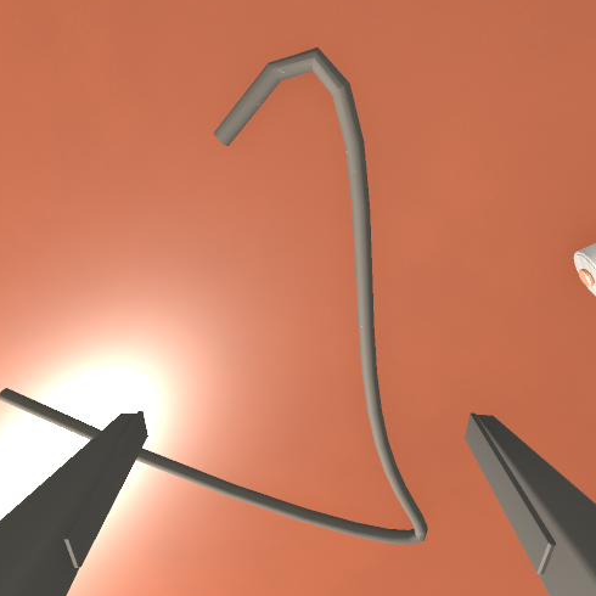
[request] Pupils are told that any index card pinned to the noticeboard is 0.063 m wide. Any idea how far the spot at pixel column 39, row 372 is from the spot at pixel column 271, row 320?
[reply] 0.098 m
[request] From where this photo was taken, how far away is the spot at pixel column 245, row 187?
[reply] 0.112 m
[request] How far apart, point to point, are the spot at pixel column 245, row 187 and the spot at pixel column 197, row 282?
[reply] 0.035 m
